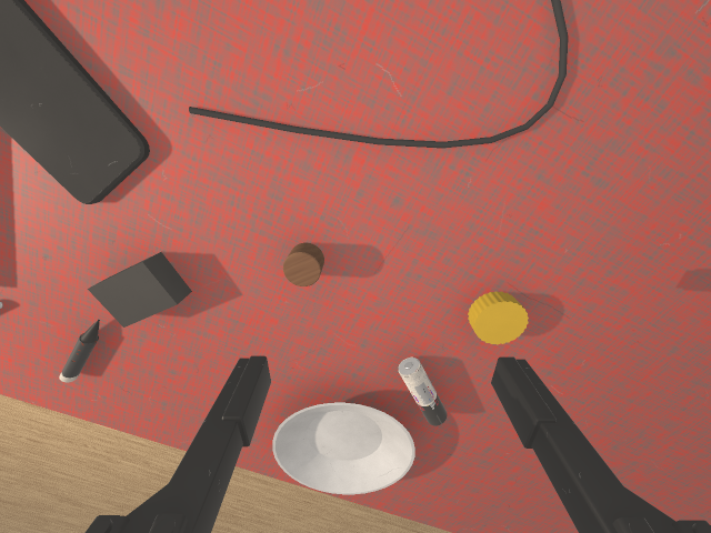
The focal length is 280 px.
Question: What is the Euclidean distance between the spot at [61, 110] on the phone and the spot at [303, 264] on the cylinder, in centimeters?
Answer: 18 centimetres.

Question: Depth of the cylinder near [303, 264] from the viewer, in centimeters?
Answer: 20 centimetres.

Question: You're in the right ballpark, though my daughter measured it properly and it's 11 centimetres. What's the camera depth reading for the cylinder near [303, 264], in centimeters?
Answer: 11 centimetres.

